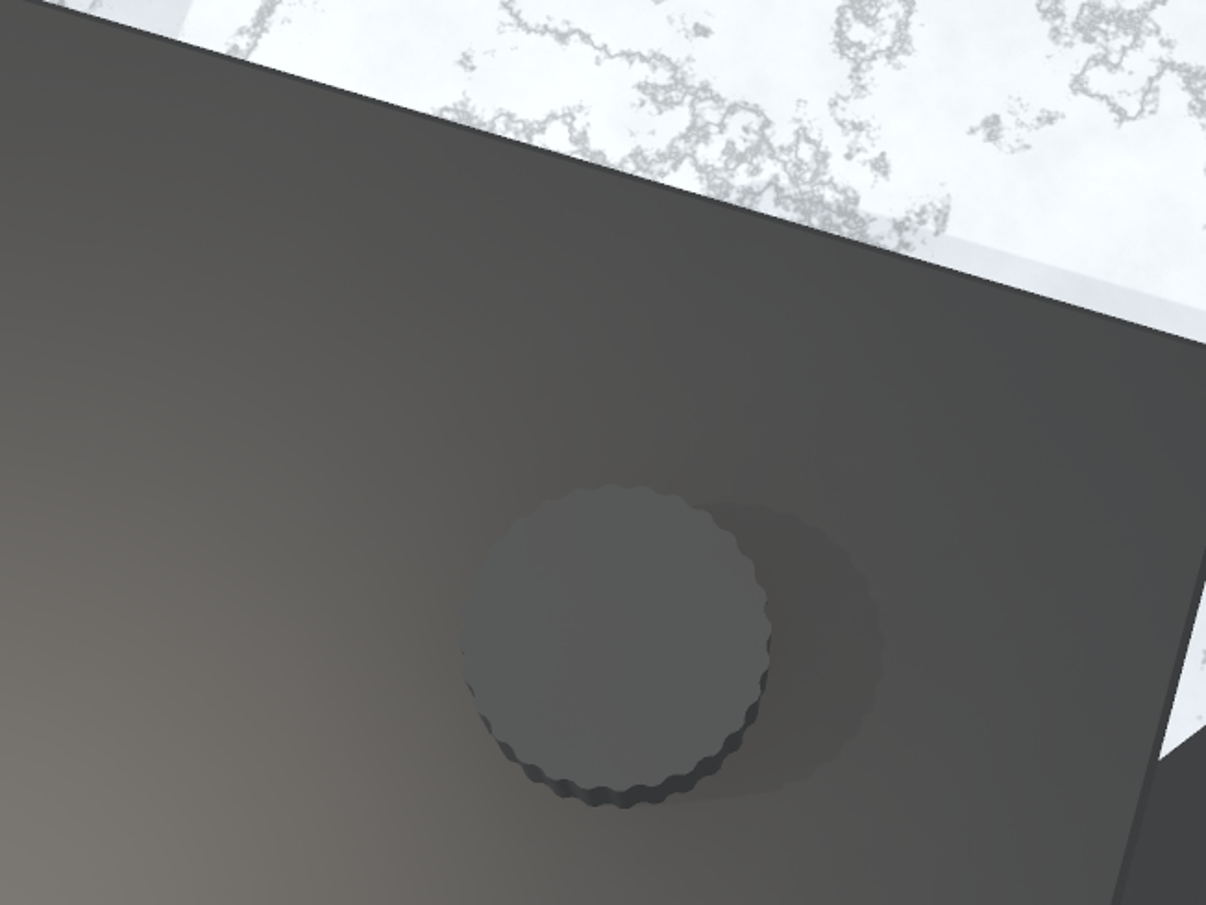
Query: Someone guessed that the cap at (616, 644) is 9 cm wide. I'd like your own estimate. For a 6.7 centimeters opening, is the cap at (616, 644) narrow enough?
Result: Yes
